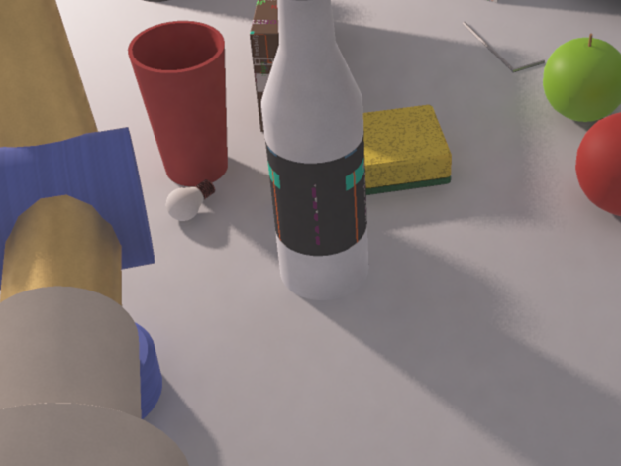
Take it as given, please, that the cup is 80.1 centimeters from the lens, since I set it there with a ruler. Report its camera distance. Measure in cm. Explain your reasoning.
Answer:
Distance ≈ 80.1 cm (from the question)
There's nothing to calculate: the depth is 80.1 cm.
